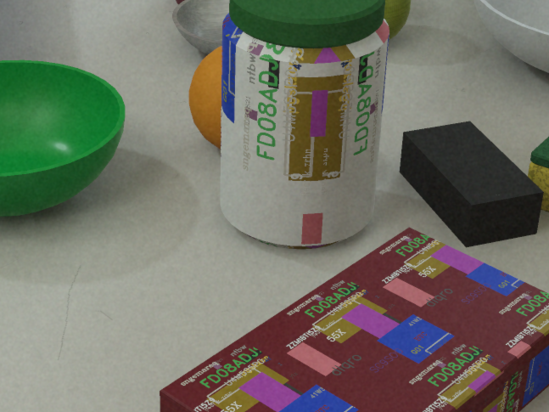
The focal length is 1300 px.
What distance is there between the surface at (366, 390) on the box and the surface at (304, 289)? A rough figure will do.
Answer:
Roughly 12 centimetres in a straight line.
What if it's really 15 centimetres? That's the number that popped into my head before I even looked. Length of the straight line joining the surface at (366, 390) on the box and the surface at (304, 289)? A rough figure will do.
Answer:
12 centimetres or so.
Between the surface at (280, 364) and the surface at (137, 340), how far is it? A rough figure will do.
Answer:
About 9 centimetres.
